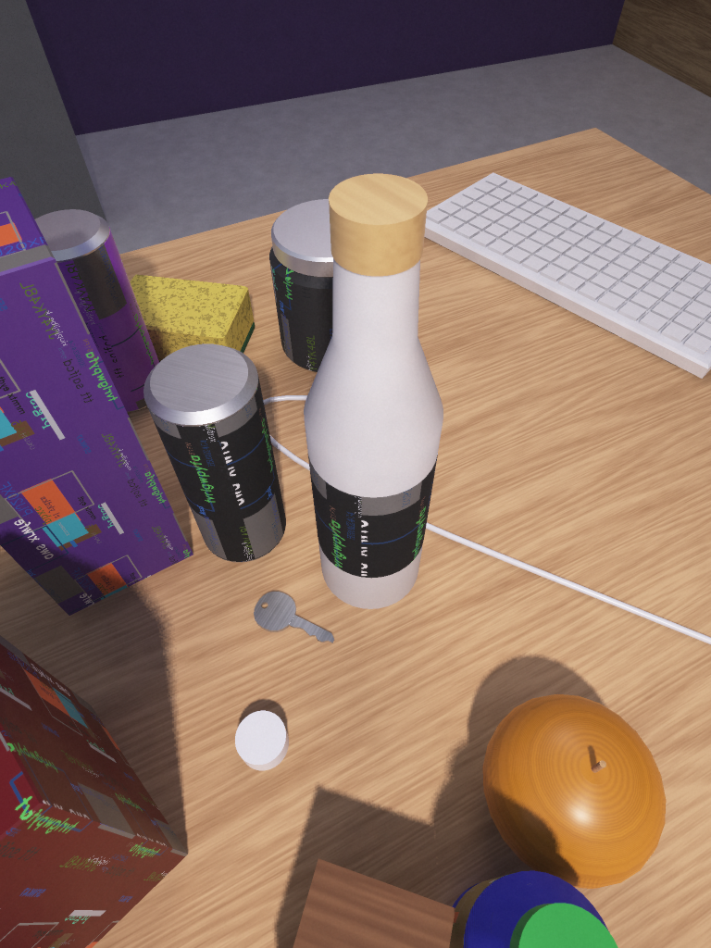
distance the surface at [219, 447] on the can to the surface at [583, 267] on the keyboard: 16 in.
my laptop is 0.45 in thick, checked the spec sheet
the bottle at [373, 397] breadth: 2 in.
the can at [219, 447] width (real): 2 in.
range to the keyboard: 20 in.
